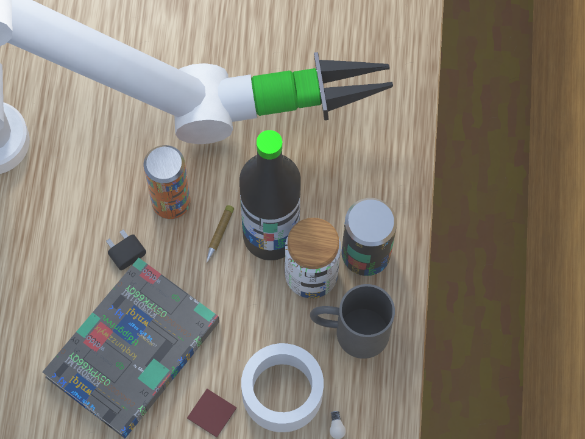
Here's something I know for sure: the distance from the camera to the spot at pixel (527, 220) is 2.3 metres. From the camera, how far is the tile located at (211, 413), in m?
1.5 metres
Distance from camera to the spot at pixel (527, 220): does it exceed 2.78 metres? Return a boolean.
false
